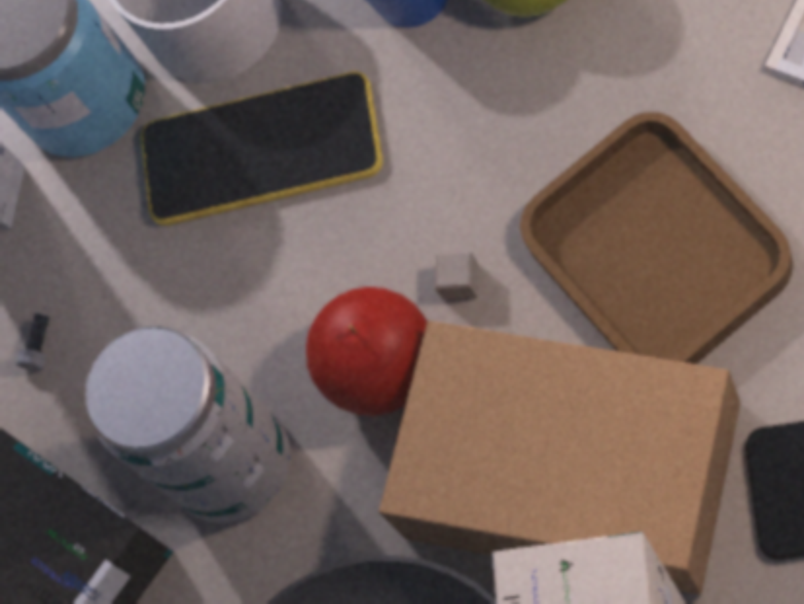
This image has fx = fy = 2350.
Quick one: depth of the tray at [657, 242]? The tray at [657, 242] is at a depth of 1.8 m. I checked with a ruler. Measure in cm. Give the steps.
Depth ≈ 180.0 cm (your figure)
There's nothing to calculate: the depth is 180.0 cm.
